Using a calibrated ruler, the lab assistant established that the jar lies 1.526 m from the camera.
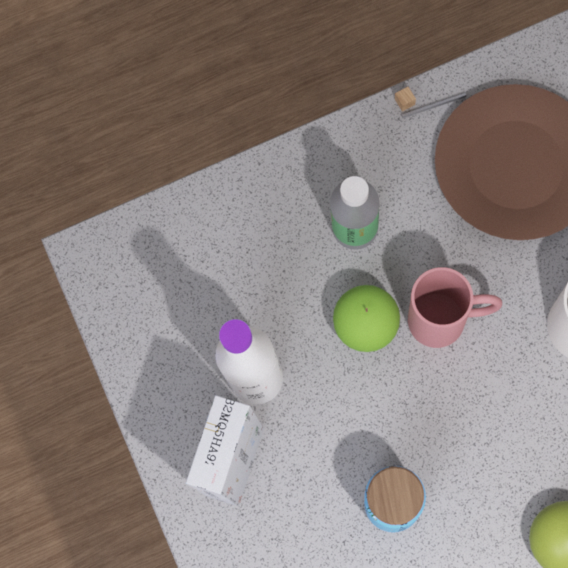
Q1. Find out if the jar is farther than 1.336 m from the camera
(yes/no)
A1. yes

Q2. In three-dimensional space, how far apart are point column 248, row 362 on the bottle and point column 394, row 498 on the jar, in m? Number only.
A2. 0.265

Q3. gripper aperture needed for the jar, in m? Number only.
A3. 0.081

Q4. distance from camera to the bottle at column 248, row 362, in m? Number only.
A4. 1.495

